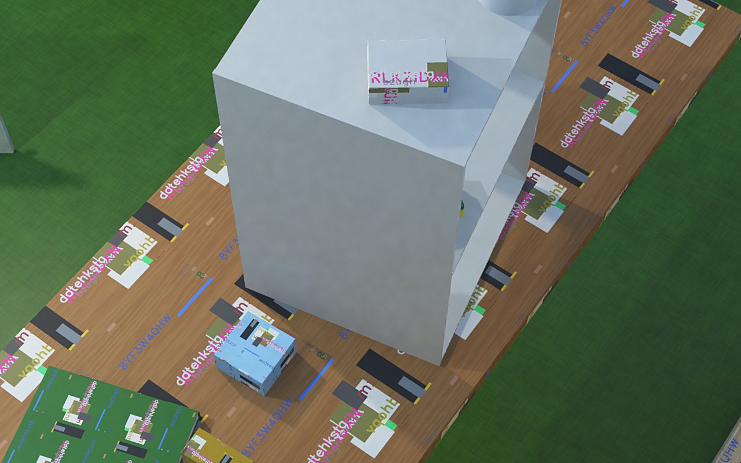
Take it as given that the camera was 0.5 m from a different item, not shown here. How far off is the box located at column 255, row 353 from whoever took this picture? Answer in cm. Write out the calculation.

Actual size ~ 9.2 cm
Edges: (228, 336), (283, 369)
Size in pixels = sqrt((283 - 228)**2 + (369 - 336)**2) = 64 px
Focal length ~ 1300 px
Depth = focal length * actual size / size in pixels = 1300 * 9.2 / 64 = 186.9 cm
